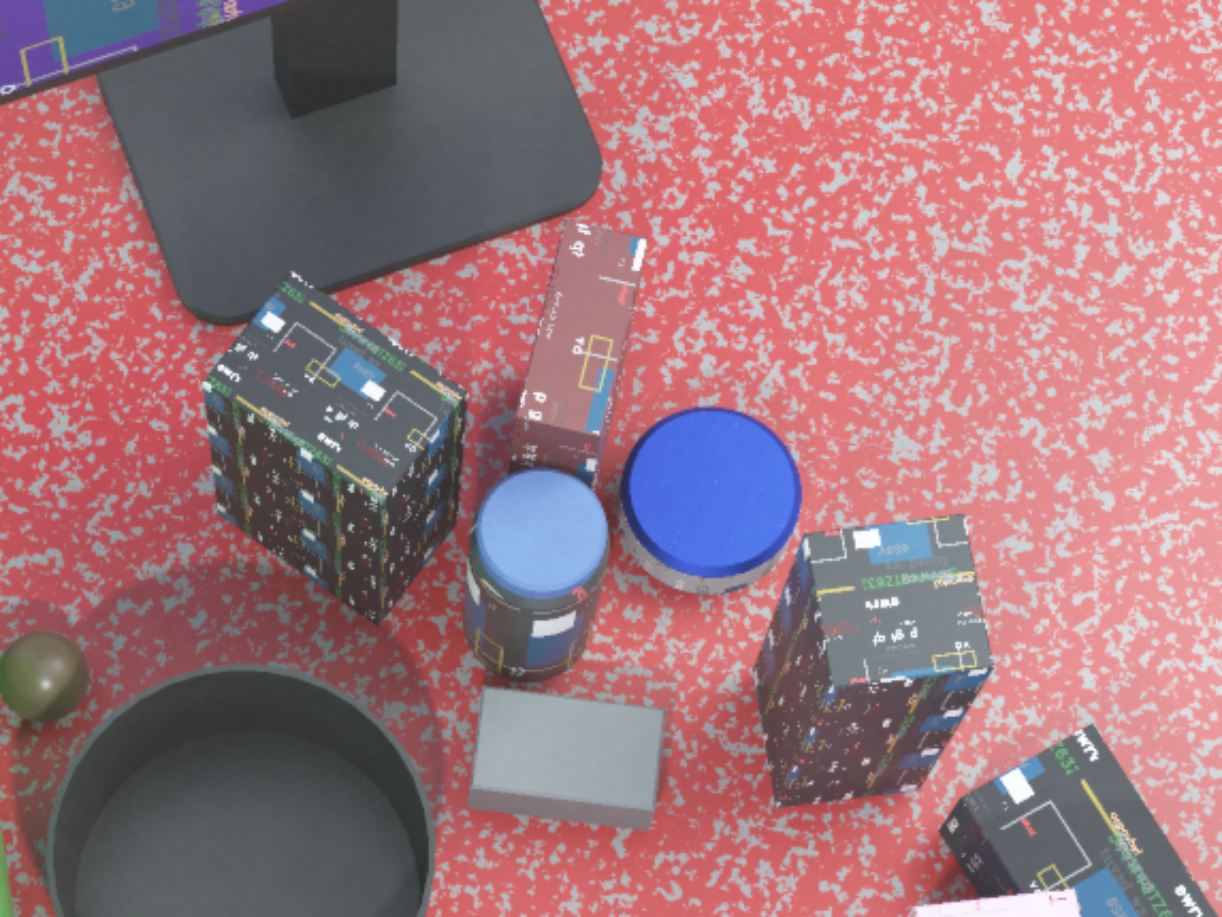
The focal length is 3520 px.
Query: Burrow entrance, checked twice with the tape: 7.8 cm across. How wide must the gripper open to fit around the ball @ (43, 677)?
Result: 4 cm.
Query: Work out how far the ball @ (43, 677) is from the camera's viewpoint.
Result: 161 cm.
